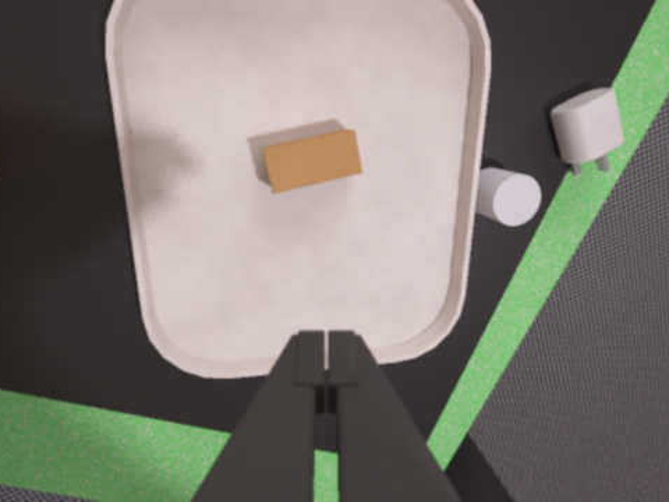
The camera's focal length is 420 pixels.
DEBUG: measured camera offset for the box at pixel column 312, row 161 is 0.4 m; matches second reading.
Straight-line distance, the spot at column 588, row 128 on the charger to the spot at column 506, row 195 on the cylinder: 0.117 m.
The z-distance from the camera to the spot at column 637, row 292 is 2.081 m.
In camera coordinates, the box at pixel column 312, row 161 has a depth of 0.4 m.
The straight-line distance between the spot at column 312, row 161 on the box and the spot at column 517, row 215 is 0.226 m.
